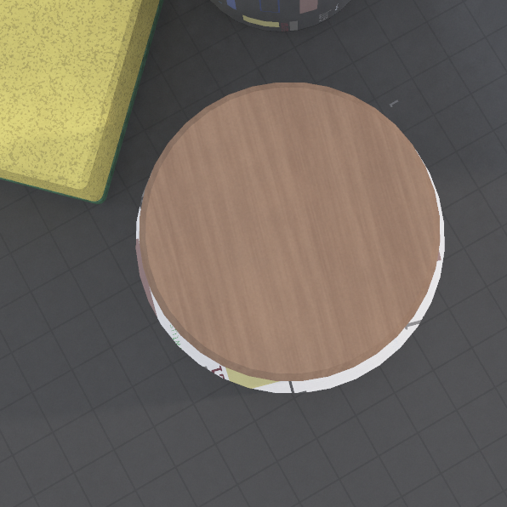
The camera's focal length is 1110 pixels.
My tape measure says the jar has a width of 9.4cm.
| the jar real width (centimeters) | 9.4 |
